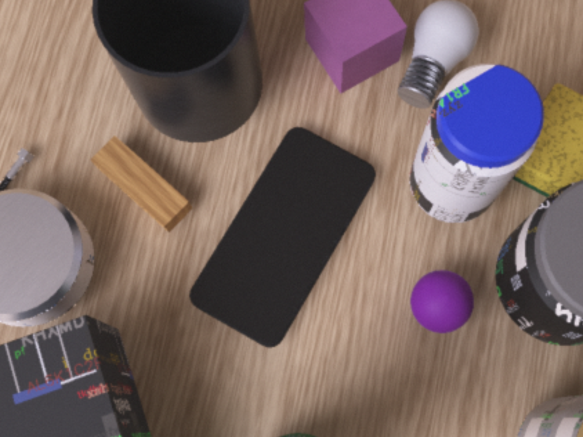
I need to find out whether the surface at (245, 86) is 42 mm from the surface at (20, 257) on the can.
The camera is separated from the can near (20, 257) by 481 mm.
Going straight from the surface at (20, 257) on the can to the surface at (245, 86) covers 176 mm.
